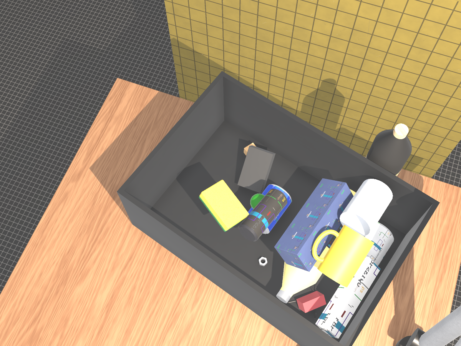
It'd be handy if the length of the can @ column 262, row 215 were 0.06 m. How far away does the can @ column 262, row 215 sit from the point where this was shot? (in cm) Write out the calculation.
Actual size ~ 14.0 cm
Opposite edges: (244, 236), (282, 192)
Apparent size = sqrt((282 - 244)**2 + (236 - 192)**2) = 58 px
Focal length ~ 570 px
Distance = focal length * actual size / apparent size = 570 * 14.0 / 58 = 137.6 cm
